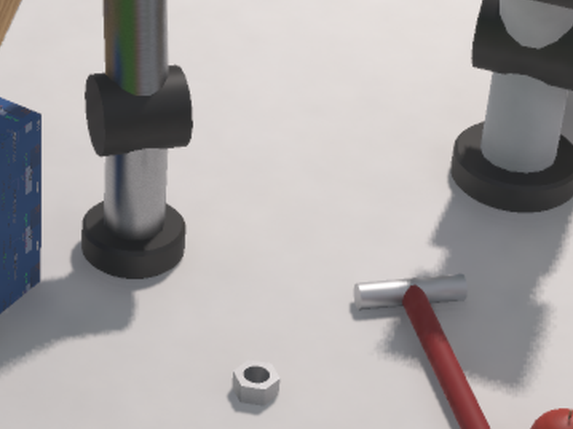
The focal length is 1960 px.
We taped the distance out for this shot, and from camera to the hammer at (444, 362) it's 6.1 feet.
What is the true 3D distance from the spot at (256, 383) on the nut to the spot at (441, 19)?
2.6 feet

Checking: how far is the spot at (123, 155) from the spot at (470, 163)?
1.4 feet

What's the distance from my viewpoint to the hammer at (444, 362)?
6.1 feet

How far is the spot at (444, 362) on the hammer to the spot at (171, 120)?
1.1 feet

